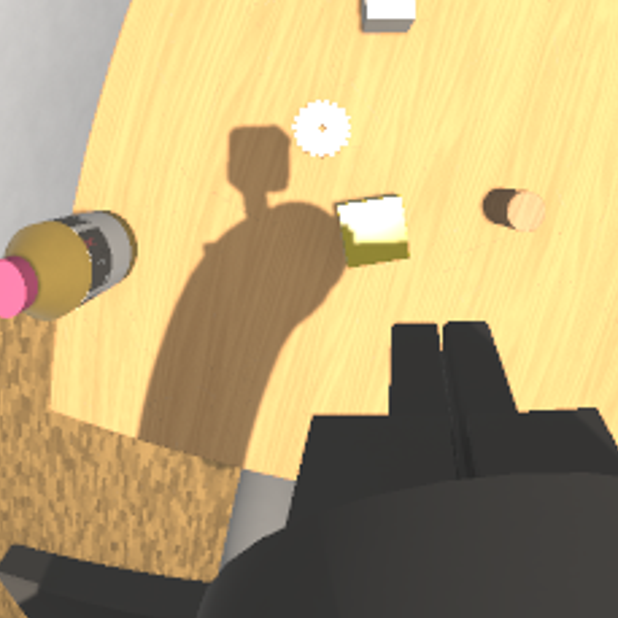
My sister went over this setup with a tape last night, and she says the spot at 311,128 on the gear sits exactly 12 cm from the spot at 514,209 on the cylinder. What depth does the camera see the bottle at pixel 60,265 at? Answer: 22.3 cm.
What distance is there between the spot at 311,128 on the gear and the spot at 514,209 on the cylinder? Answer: From what you told me, 12 cm.
